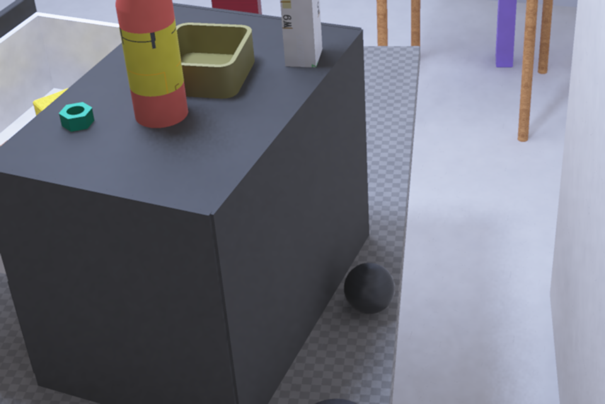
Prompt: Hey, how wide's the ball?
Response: About 65 millimetres

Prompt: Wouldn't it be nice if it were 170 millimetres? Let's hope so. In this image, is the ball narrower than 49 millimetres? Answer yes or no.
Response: No

